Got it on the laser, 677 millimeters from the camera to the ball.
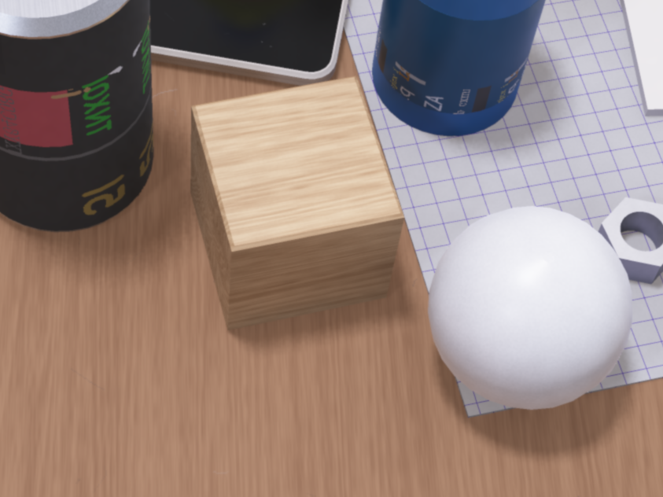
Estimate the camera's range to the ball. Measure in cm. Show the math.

Depth: about 67.7 cm (as stated)
Answer: 67.7 cm
